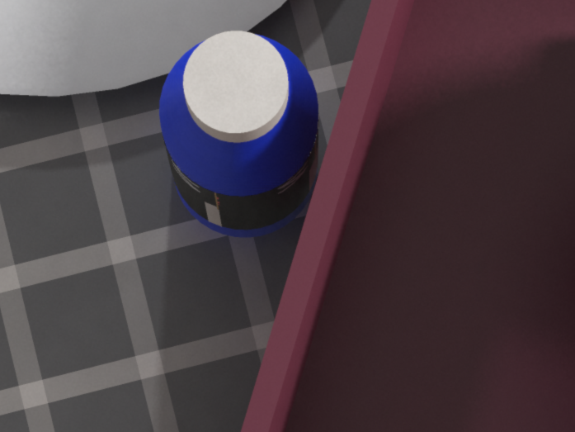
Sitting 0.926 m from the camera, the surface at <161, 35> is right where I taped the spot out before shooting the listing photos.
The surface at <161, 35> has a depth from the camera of 0.926 m.
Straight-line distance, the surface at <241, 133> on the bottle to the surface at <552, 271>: 0.156 m.
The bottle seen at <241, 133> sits 0.809 m from the camera.
